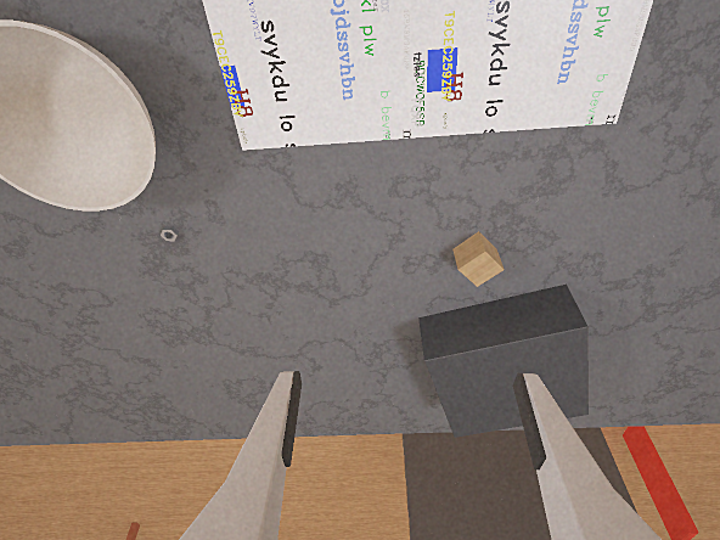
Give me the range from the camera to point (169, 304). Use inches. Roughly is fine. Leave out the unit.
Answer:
19
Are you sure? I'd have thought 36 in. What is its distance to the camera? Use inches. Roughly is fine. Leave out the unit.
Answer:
19
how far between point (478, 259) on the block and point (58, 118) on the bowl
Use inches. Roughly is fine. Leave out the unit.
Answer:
14
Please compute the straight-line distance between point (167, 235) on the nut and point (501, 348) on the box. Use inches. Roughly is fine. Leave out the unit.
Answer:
13
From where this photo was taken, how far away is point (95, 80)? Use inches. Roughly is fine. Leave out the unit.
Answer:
13
